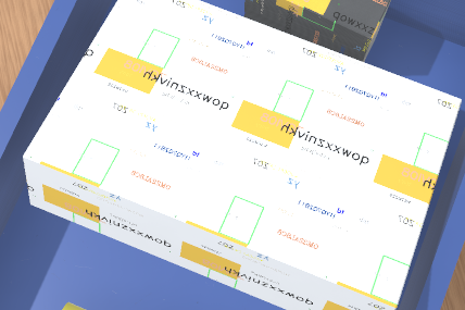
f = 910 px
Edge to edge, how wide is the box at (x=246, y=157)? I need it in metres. 0.234
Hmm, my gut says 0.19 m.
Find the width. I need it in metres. 0.234
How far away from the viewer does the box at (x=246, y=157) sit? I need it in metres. 0.558
